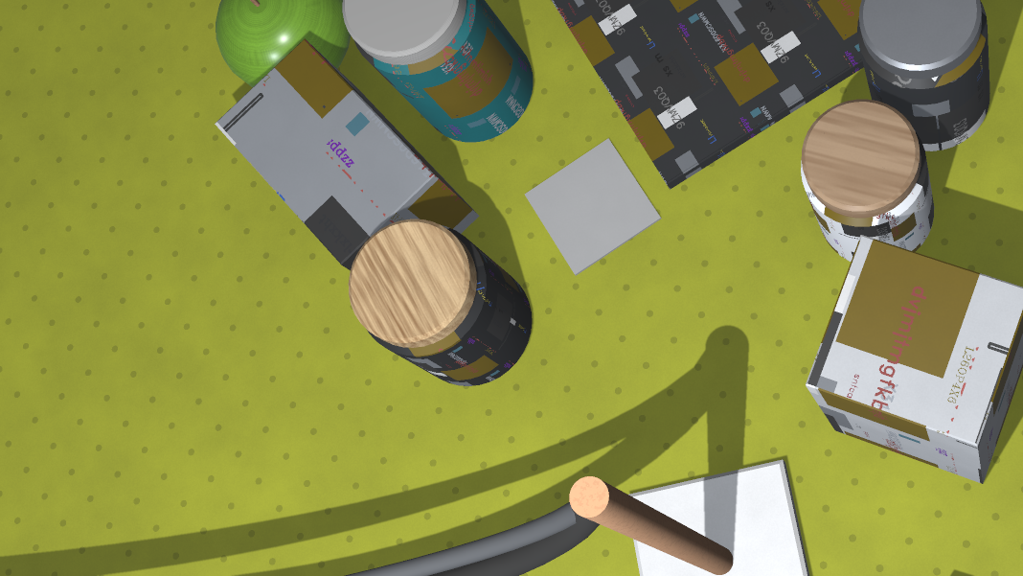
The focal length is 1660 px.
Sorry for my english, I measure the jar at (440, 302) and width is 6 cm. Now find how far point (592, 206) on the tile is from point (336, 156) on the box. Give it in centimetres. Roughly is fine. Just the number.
13
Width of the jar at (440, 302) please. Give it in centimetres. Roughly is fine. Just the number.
6
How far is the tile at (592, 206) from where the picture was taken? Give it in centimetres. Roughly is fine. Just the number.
85
